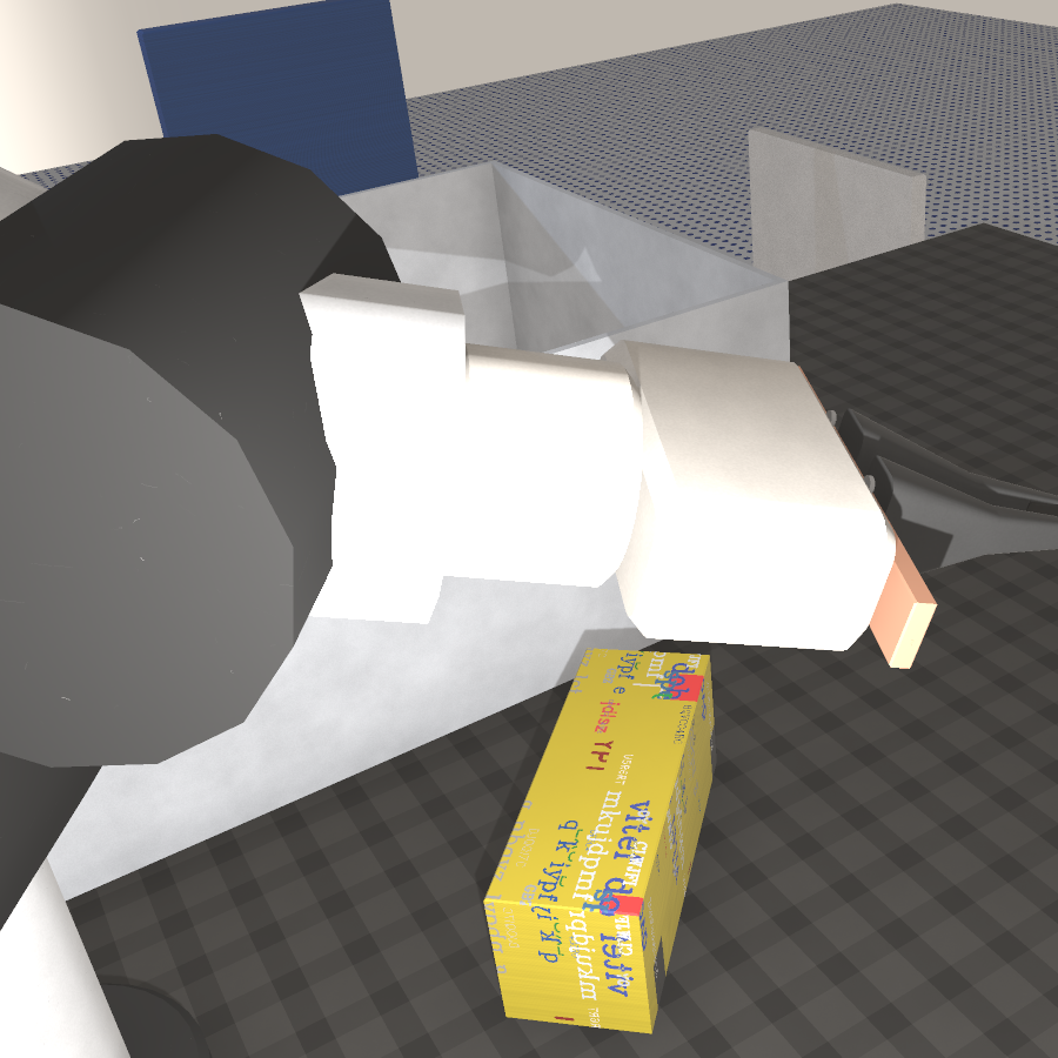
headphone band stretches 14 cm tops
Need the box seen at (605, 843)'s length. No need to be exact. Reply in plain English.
It comes to about 20 cm.

